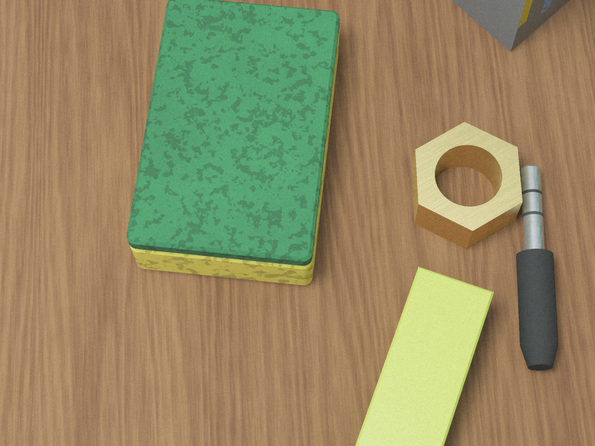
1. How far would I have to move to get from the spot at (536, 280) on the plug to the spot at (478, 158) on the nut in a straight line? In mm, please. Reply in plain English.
Going straight from the spot at (536, 280) on the plug to the spot at (478, 158) on the nut covers 45 mm.
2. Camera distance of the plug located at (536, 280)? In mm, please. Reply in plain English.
Along the camera's viewing axis, the plug located at (536, 280) is 376 mm out.
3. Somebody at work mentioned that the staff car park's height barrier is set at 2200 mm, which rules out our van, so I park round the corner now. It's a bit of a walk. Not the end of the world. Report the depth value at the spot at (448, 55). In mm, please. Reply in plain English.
The distance between the lens and the spot at (448, 55) is 418 mm.
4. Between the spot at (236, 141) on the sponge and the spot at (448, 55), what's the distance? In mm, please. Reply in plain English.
The 3D distance between the spot at (236, 141) on the sponge and the spot at (448, 55) comes to 86 mm.
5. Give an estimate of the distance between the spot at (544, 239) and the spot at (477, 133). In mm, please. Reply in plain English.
Going straight from the spot at (544, 239) to the spot at (477, 133) covers 40 mm.
